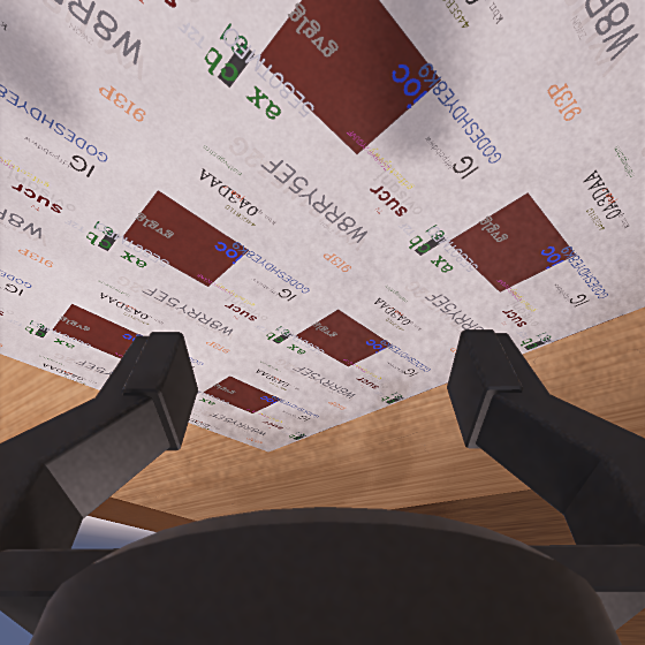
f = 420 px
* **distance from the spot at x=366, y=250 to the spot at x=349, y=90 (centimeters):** 4.7
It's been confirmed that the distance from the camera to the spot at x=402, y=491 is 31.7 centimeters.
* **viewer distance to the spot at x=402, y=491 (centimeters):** 31.7
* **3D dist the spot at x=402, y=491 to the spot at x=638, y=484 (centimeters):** 26.9
